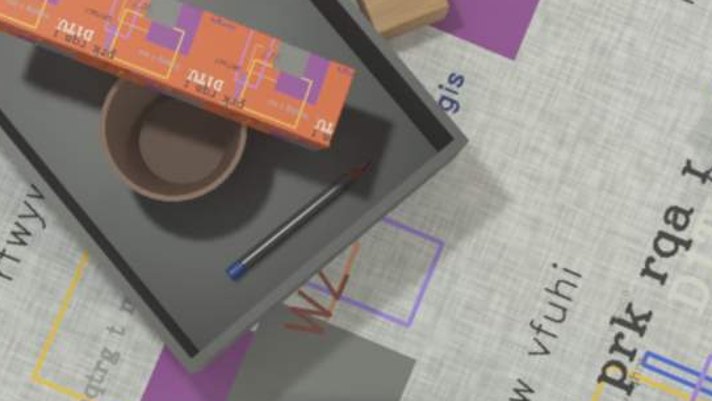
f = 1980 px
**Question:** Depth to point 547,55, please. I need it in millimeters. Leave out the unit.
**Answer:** 1221

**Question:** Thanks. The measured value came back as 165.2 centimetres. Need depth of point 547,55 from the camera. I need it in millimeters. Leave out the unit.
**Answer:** 1652

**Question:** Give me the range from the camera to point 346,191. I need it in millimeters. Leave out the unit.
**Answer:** 1638

